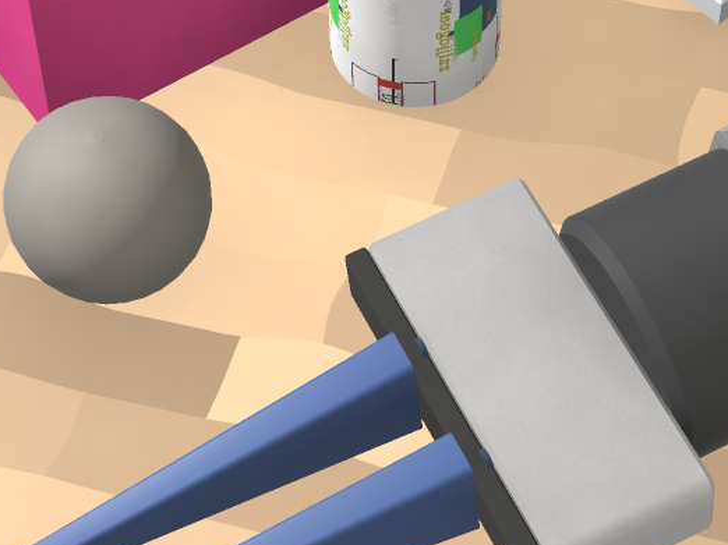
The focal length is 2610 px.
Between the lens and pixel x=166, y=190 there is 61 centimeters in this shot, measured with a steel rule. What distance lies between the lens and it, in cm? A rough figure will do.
61 centimeters
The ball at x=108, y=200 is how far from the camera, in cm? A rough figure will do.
approximately 60 centimeters
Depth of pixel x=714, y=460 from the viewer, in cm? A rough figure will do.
approximately 61 centimeters
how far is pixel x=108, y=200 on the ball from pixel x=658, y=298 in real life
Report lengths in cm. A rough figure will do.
approximately 20 centimeters
